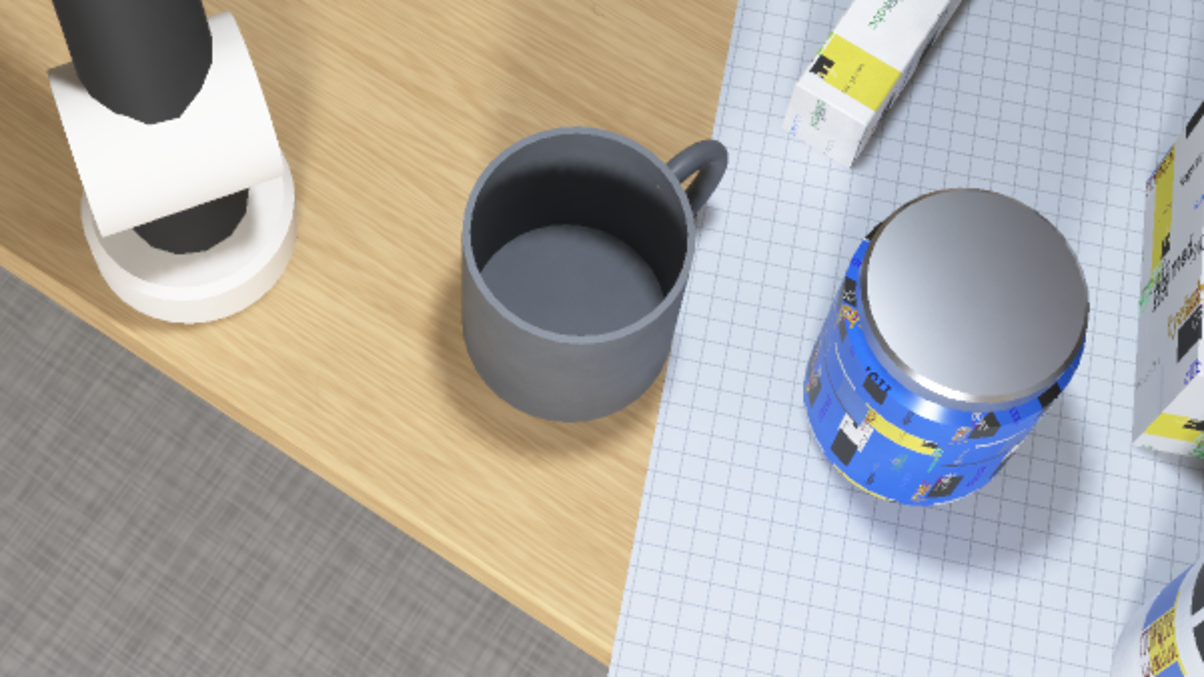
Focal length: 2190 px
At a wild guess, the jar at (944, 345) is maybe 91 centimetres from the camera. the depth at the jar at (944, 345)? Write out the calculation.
True size ~ 8.5 cm
Edges: (843, 280), (1045, 414)
Apparent size = sqrt((1045 - 843)**2 + (414 - 280)**2) = 242 px
Depth = focal length * true size / apparent size = 2190 * 8.5 / 242 = 76.9 cm
